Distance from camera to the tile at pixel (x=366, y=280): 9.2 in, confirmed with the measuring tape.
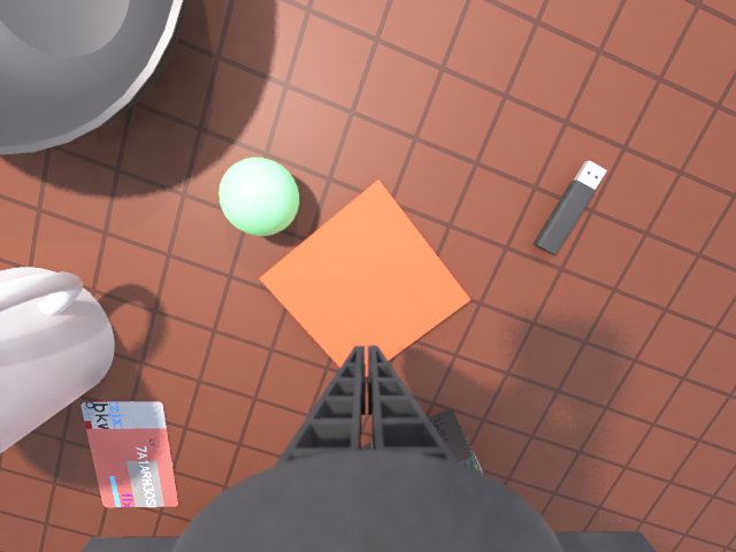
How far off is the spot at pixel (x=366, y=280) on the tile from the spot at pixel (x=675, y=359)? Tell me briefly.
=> I get 9.6 in.
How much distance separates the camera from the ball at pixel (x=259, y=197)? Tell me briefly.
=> 7.2 in.
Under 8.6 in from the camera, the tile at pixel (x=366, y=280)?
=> no
